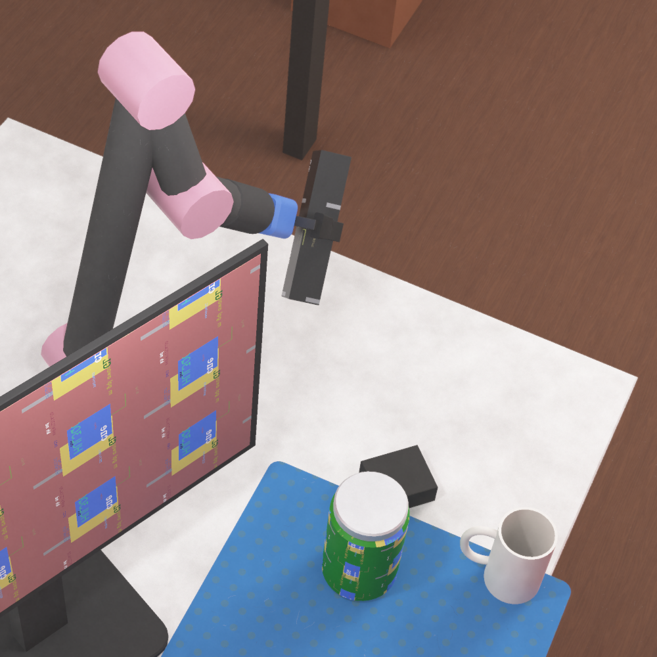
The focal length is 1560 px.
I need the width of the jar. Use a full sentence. The jar has a width of 0.08 m.
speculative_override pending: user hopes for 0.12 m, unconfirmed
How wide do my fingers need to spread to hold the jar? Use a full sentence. The true width of the jar is 0.08 m.
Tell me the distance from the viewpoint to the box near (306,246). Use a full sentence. The distance from the camera to the box near (306,246) is 1.9 m.
